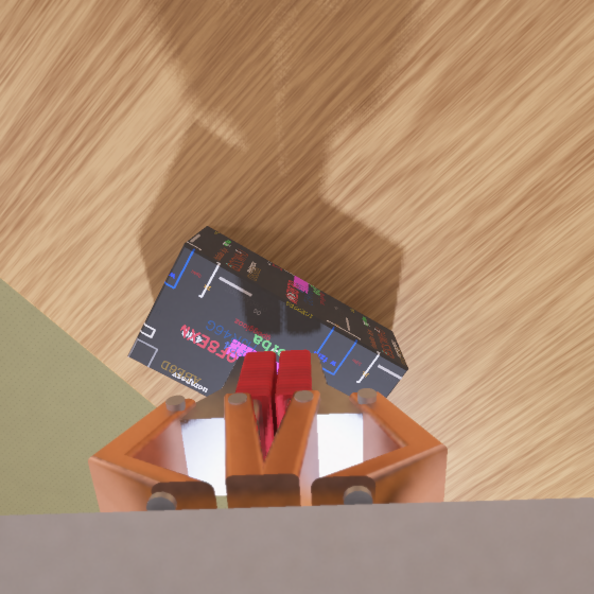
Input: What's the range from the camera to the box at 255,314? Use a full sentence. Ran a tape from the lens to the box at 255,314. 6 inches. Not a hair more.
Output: Seen from the camera, the box at 255,314 lies at a depth of 6 inches.
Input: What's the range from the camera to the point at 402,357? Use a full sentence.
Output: The camera is separated from the point at 402,357 by 6.5 inches.
